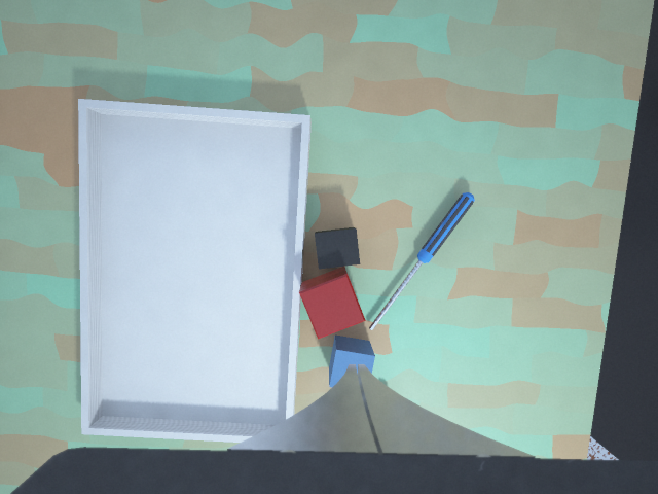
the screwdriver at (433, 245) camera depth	29.2 cm
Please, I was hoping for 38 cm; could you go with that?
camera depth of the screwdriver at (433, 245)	29.2 cm
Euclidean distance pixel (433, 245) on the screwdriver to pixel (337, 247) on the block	8.9 cm
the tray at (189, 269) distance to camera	30.1 cm
